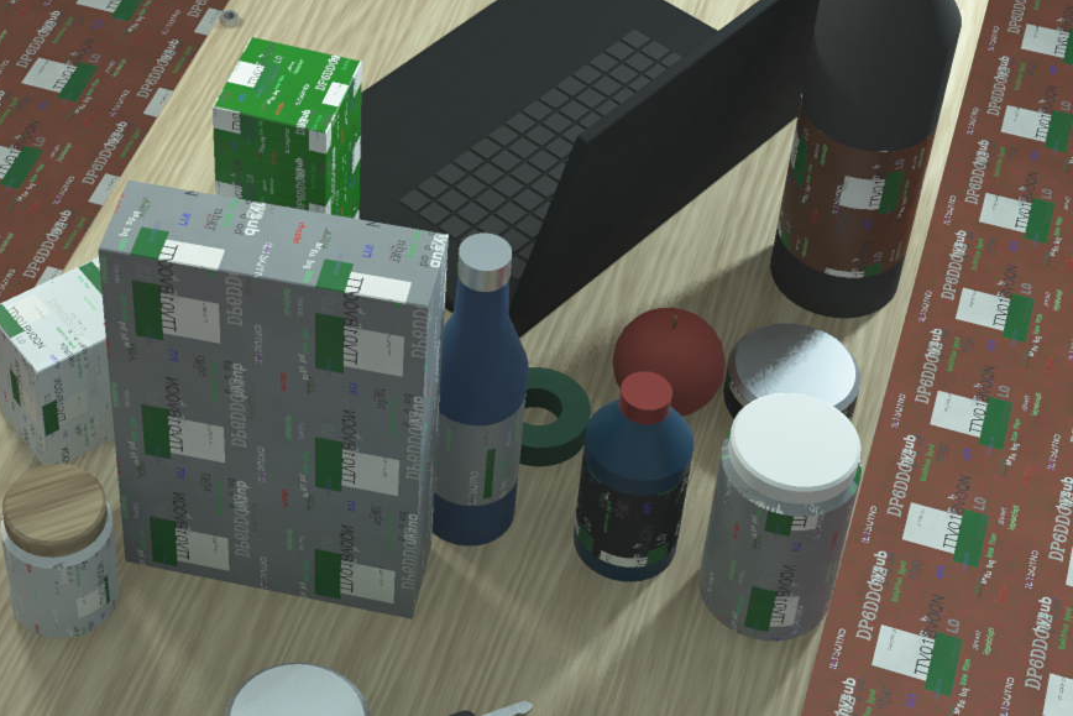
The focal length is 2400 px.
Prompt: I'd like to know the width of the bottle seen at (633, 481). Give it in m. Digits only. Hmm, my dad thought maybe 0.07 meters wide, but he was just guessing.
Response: 0.06

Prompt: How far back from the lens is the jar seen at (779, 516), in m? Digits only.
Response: 1.36

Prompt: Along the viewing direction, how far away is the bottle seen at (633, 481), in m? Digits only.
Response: 1.41

